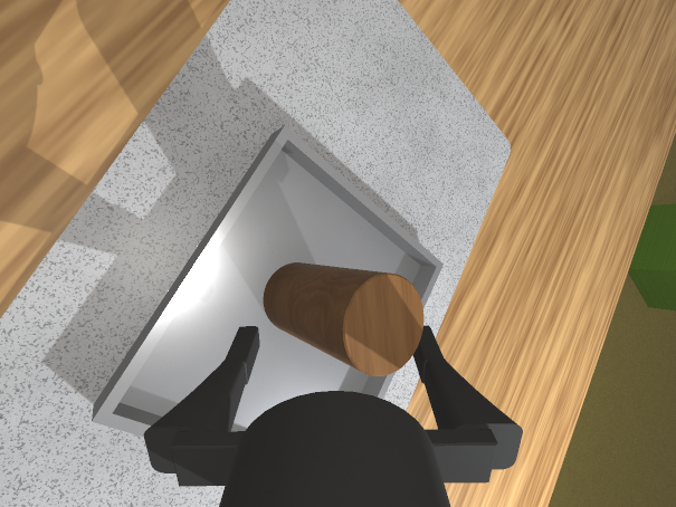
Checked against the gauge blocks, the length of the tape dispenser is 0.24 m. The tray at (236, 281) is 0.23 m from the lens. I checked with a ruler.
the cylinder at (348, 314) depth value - 0.16 m
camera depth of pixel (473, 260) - 0.36 m
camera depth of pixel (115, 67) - 0.2 m
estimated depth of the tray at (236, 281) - 0.23 m
